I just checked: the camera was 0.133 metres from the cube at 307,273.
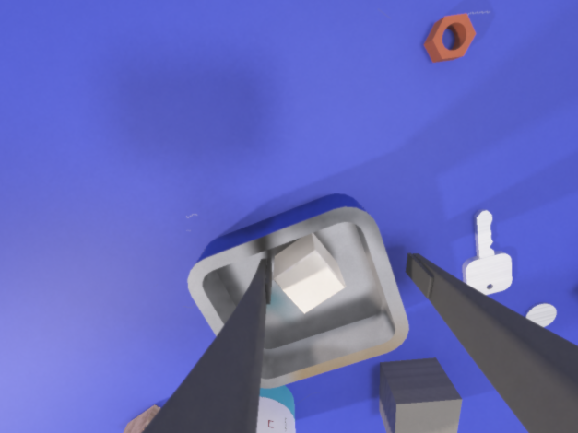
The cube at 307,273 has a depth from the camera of 0.133 metres.
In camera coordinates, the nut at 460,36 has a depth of 0.123 metres.
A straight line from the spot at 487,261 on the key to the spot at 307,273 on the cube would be 0.111 metres long.
